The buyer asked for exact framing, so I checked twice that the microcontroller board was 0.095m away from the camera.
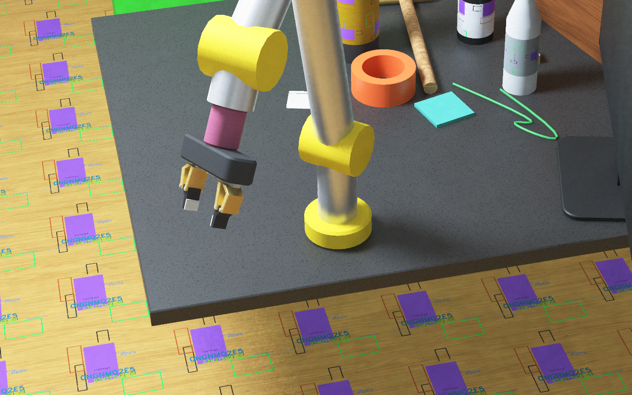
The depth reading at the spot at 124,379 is 3.18m.
